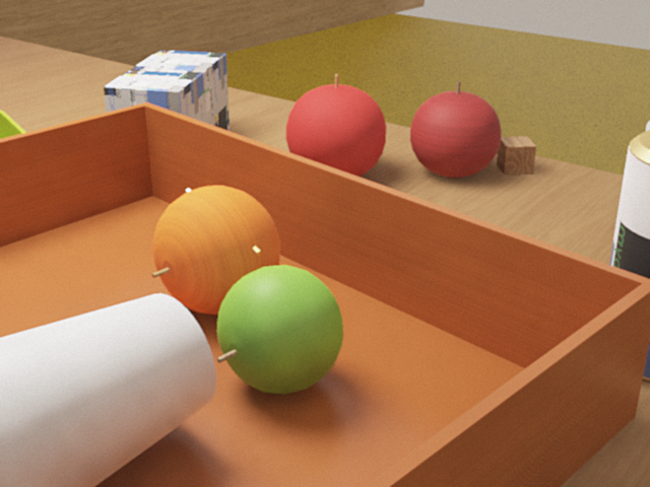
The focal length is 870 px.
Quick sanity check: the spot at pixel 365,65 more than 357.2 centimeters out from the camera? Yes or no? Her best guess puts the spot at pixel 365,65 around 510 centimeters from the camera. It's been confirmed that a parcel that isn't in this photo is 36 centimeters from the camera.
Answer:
yes
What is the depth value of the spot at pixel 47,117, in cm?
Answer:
86.1
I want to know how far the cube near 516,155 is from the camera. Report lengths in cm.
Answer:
71.4
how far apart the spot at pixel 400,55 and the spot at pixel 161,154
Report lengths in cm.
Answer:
401.8
